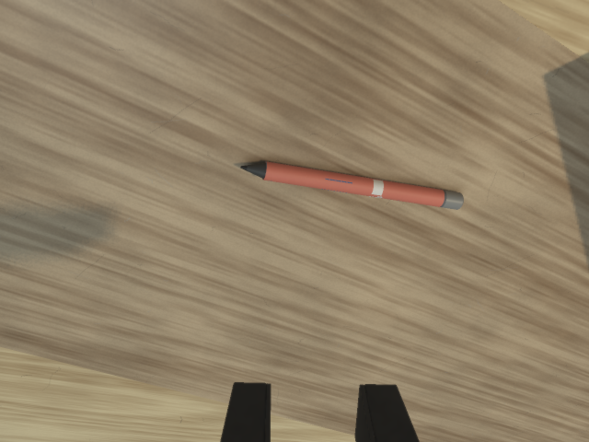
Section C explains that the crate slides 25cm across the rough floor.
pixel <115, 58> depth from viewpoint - 19.9cm
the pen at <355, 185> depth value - 23.9cm
